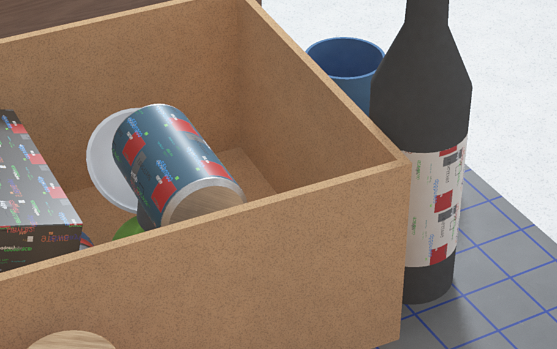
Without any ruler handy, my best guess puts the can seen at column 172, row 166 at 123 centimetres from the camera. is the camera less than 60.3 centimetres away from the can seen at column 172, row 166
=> no
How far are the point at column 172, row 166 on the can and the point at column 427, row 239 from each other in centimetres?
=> 22.1
